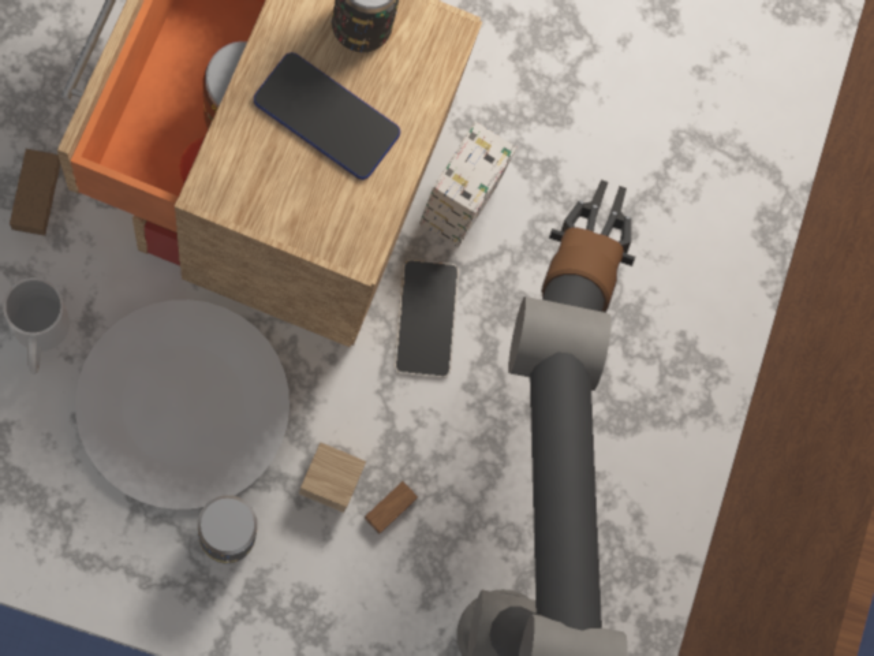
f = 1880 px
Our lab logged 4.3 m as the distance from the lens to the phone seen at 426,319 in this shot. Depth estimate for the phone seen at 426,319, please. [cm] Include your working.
Depth = 430.0 cm (as stated)
Answer: 430.0 cm
